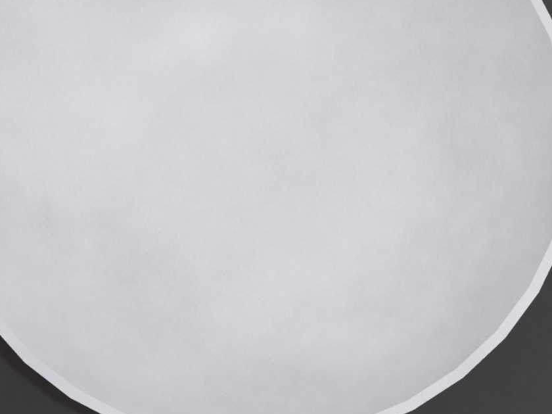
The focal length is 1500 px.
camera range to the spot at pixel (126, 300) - 454 millimetres
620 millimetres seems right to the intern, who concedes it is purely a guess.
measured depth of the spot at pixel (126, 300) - 454 millimetres
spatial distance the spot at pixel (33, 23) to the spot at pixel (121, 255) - 76 millimetres
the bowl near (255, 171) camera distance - 472 millimetres
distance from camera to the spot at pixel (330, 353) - 443 millimetres
